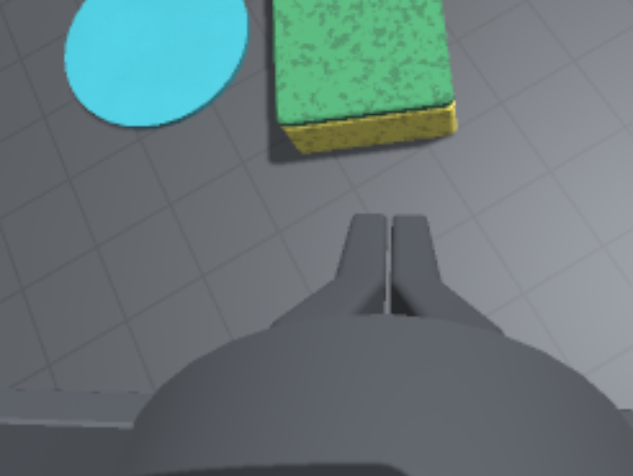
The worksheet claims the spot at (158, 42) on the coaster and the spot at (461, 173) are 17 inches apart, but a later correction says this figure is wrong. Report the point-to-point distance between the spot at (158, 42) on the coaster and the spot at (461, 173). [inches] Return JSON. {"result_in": 6}
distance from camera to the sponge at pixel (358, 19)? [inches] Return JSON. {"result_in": 10.6}
